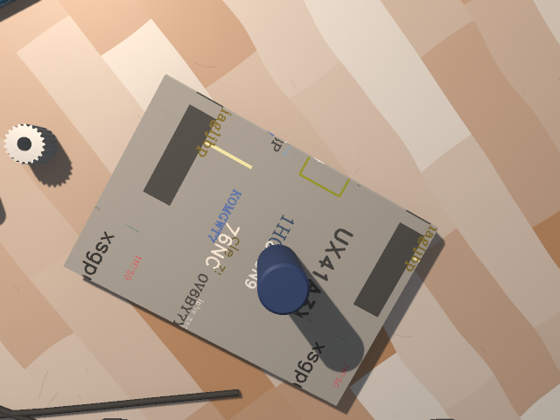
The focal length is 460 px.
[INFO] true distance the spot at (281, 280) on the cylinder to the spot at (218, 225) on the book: 7.1 centimetres
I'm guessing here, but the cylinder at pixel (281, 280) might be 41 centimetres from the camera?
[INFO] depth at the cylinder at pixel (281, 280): 21.7 centimetres
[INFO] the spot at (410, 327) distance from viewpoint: 30 centimetres
